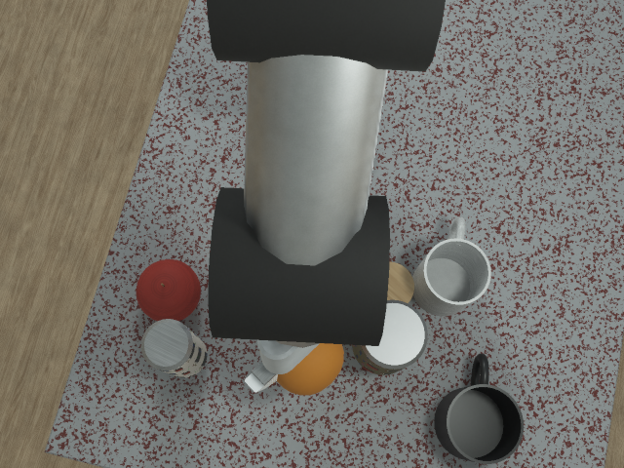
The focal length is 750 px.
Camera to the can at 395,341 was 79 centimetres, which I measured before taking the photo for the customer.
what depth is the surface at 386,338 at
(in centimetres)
79.1 centimetres

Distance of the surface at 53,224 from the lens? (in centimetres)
179.4 centimetres

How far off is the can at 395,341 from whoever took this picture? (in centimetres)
79 centimetres

